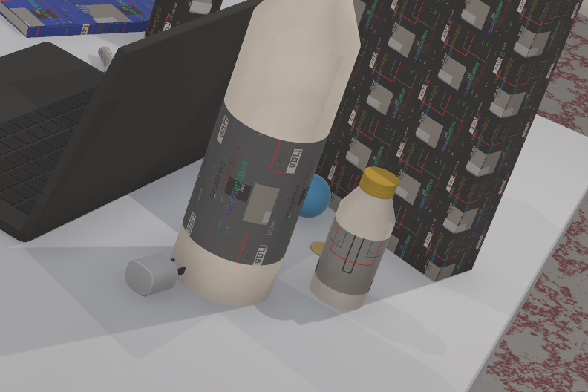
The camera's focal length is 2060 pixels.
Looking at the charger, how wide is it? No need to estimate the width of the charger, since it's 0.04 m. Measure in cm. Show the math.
Physical size = 4.0 cm (as stated)
No estimate is needed, so the answer is 4.0 cm.
